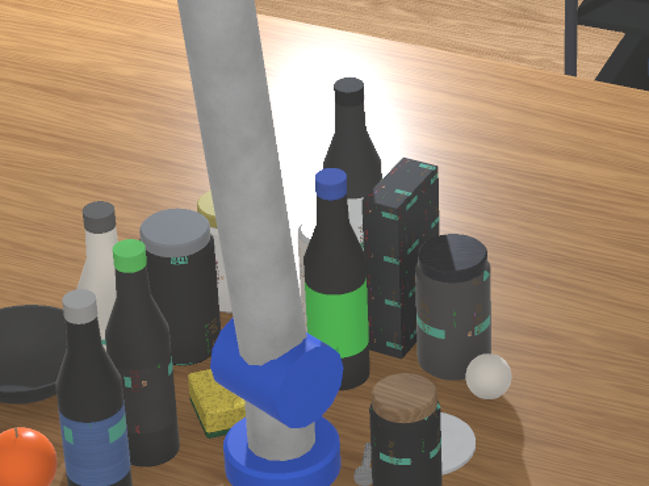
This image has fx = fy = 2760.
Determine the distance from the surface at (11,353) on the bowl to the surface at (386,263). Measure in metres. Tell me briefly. Just about 0.4 m.
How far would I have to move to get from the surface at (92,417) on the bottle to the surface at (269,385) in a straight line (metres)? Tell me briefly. Around 0.16 m.
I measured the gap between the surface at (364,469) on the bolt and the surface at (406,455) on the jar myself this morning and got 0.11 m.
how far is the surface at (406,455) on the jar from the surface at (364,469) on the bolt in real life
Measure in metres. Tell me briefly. I get 0.11 m.
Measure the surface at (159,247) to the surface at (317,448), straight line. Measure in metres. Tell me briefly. I get 0.24 m.
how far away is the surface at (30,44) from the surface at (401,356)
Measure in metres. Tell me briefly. 0.72 m
